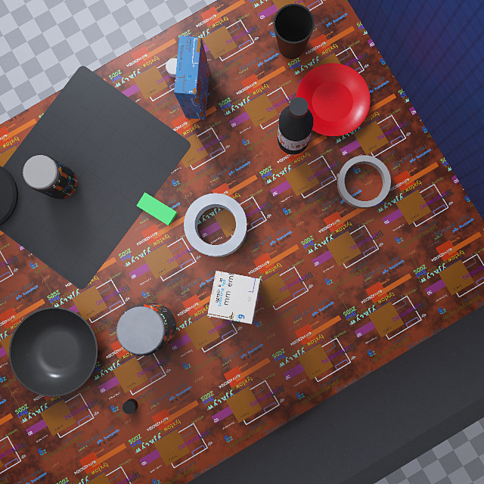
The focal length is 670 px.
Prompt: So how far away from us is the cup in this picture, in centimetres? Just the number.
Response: 127.4

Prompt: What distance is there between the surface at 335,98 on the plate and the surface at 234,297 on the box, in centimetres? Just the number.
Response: 47.3

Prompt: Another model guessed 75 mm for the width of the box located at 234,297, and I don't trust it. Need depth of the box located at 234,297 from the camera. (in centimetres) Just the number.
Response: 103.8

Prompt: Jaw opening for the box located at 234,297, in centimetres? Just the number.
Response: 7.2

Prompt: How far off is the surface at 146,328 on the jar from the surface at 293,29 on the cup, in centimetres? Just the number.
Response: 62.6

